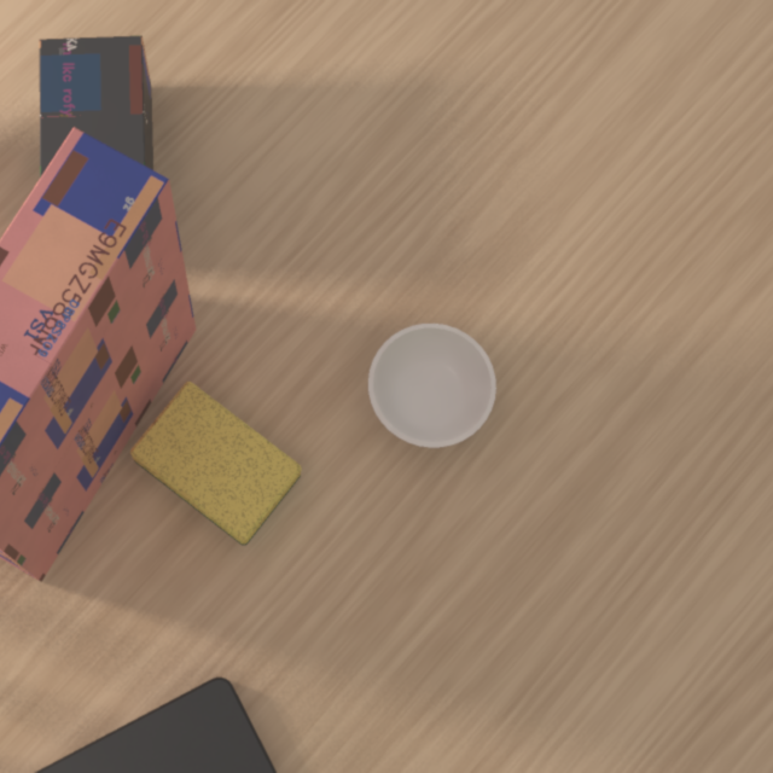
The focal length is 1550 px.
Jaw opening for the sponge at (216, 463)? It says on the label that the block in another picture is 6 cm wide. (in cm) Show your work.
Distance ≈ 96.2 cm
Edge pixels: (186, 500), (245, 424)
Span in pixels = √((245 - 186)² + (500 - 424)²) = 96 px
Actual span = distance × span in pixels / focal length = 96.2 × 96 / 1550 = 6.0 cm
